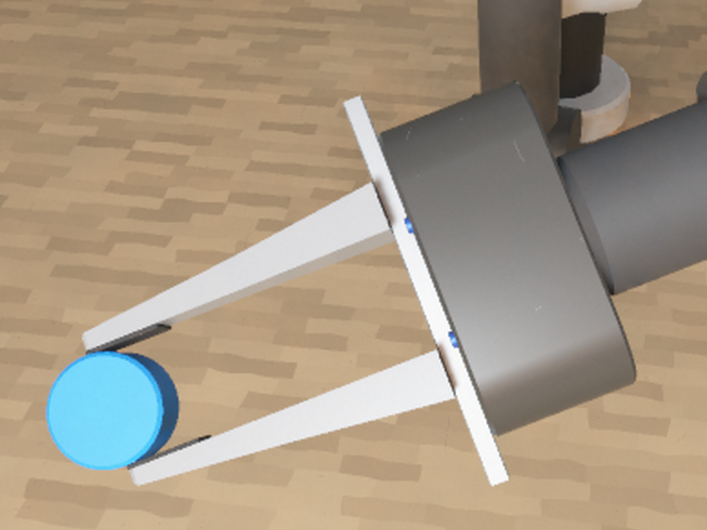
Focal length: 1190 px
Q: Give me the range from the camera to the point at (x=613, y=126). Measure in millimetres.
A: I'd say 1081mm.
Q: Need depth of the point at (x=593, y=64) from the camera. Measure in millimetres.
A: I'd estimate 1063mm.
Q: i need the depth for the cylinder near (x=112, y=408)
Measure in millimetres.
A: Looks like 338mm.
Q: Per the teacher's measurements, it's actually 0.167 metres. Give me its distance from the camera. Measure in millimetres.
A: 167mm from the camera.
